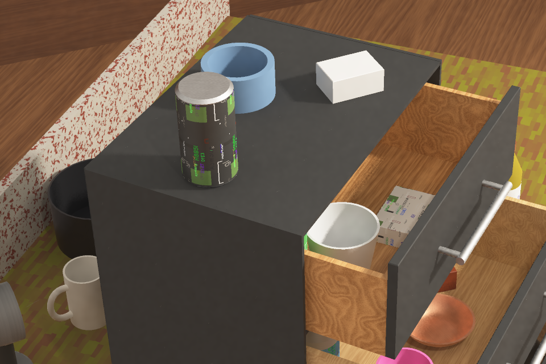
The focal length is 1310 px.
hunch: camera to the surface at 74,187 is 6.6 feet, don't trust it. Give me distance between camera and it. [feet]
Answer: about 7.2 feet
